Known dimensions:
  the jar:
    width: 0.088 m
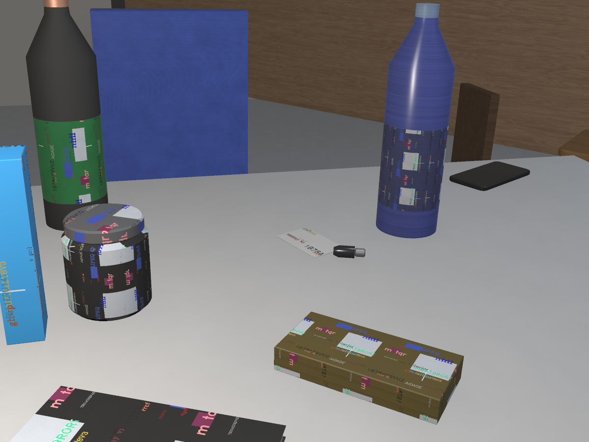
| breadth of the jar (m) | 0.088 |
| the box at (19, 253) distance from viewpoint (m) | 0.637 |
